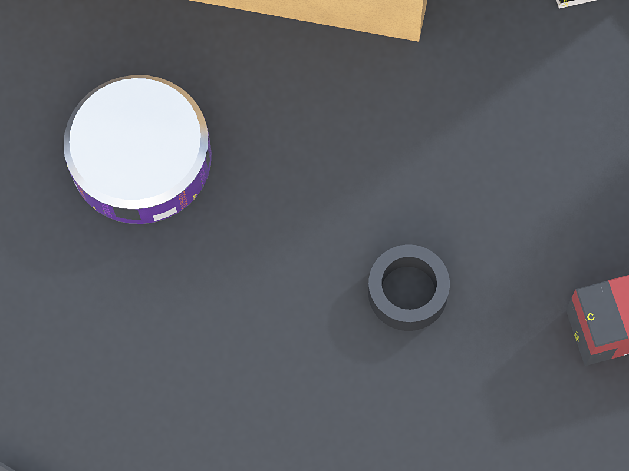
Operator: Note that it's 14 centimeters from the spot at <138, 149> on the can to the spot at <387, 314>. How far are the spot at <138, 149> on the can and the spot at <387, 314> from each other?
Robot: Taking depth into account, the spot at <138, 149> on the can and the spot at <387, 314> are 14 centimeters apart.
